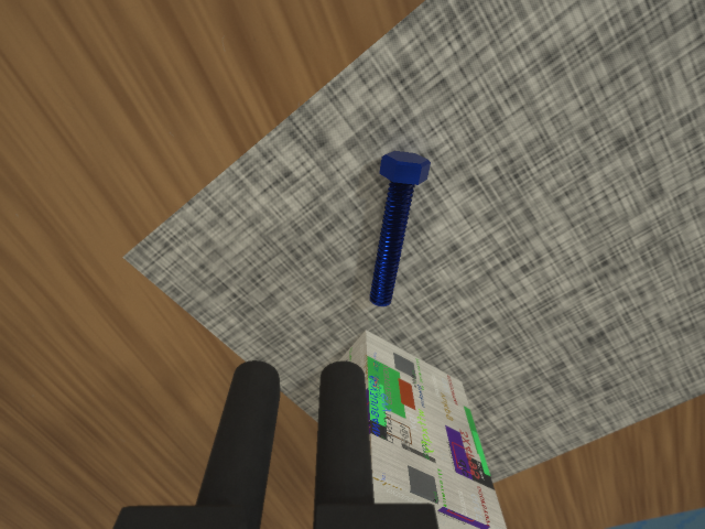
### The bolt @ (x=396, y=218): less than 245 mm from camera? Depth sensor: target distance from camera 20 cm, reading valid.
yes

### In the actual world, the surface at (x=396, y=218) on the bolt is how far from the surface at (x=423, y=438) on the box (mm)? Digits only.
106

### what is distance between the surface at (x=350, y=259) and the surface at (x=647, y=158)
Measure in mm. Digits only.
149

